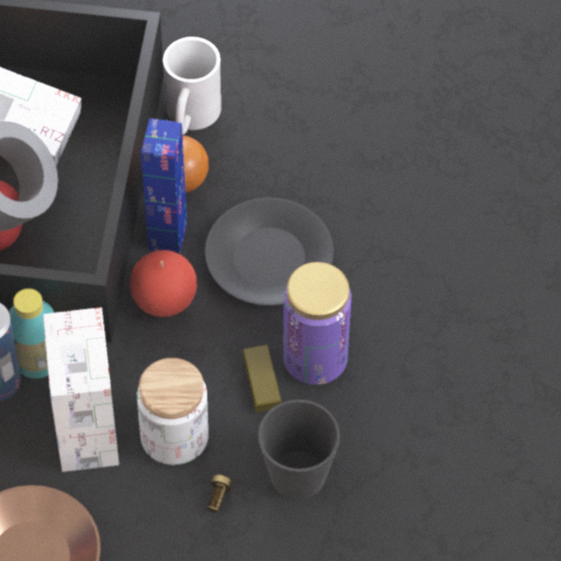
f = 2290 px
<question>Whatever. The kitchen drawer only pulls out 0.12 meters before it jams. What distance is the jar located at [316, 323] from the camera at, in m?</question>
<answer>2.42</answer>
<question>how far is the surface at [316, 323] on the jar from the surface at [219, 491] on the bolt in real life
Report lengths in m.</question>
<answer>0.21</answer>
